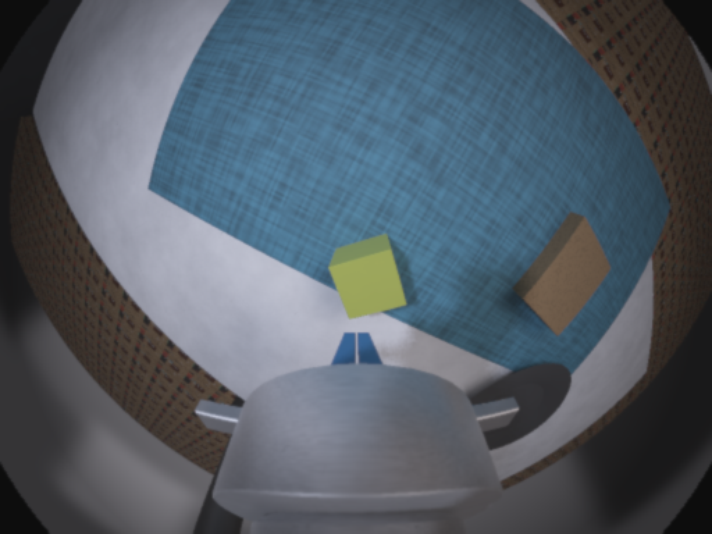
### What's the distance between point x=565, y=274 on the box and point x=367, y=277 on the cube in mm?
approx. 199mm

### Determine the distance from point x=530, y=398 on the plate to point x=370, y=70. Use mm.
approx. 458mm

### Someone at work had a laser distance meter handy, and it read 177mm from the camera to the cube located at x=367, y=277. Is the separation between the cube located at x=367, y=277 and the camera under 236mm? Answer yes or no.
yes

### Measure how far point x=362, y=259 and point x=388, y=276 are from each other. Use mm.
approx. 22mm

